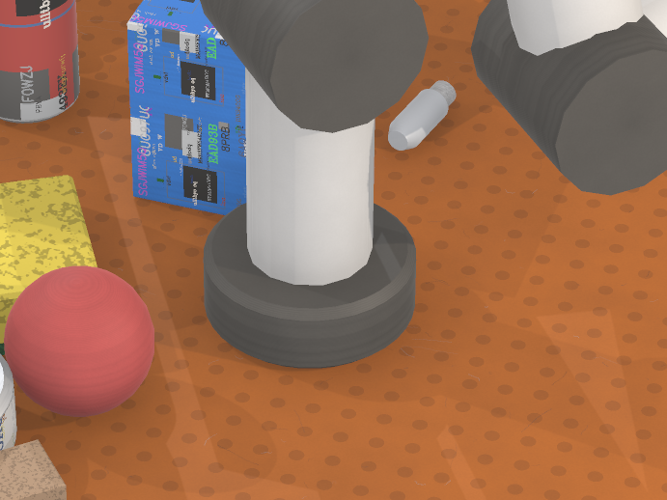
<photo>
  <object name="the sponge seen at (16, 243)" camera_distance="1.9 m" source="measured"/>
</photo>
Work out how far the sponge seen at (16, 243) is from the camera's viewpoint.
1.9 m
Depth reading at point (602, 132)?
1.8 m
